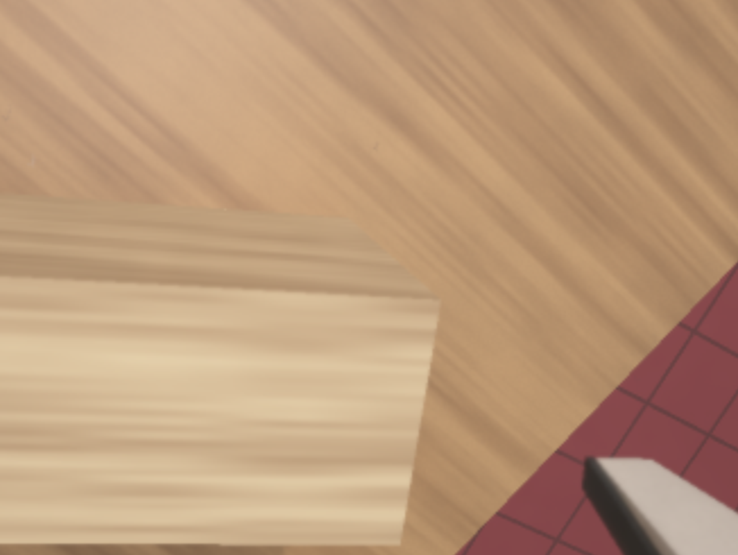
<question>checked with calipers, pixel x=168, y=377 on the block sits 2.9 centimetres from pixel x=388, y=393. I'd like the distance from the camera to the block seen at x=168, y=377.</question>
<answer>Around 10.3 centimetres.</answer>
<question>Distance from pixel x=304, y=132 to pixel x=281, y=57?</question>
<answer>Around 1.3 centimetres.</answer>
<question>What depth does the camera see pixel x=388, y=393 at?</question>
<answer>Around 11.3 centimetres.</answer>
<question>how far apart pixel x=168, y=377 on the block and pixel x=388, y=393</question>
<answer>2.9 centimetres.</answer>
